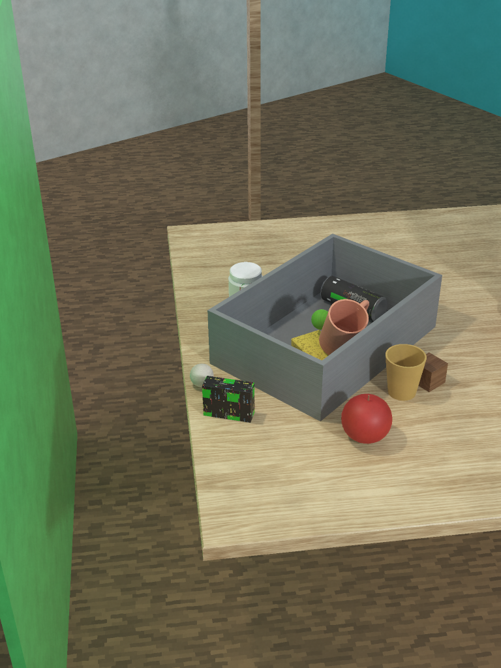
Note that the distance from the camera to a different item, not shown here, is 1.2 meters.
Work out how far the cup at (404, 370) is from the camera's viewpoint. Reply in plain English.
The camera sees the cup at (404, 370) at a depth of 1.53 meters.
